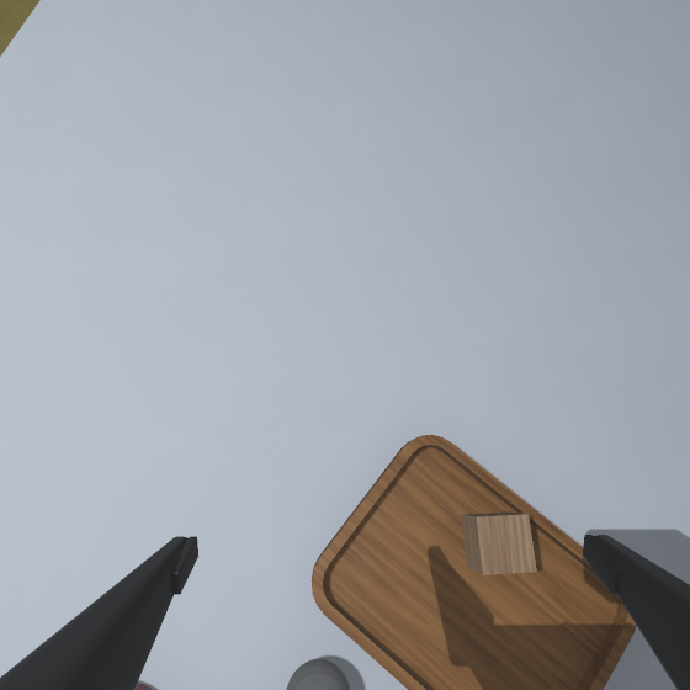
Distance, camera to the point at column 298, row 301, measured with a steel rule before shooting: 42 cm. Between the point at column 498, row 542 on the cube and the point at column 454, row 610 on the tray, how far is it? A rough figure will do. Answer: 7 cm
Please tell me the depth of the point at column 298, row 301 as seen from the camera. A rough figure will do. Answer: 42 cm
